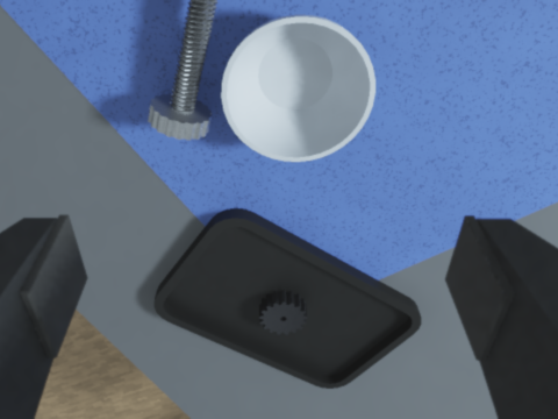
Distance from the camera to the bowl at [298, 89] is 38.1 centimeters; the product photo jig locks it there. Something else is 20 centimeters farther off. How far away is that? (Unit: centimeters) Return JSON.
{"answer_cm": 58.1}
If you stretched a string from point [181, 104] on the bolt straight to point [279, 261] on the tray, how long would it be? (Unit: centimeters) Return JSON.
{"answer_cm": 19.2}
